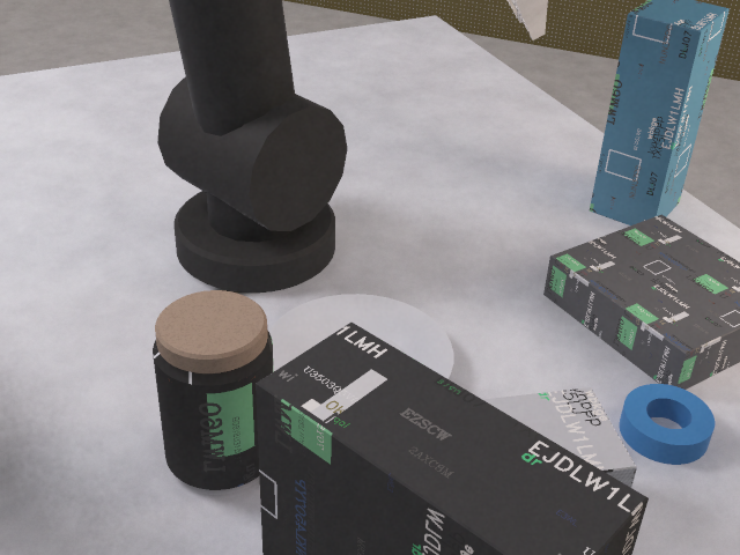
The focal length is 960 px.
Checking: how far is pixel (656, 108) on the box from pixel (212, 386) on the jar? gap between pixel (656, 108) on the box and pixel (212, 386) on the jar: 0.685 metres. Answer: 0.685 metres
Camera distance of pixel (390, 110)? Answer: 1.542 metres
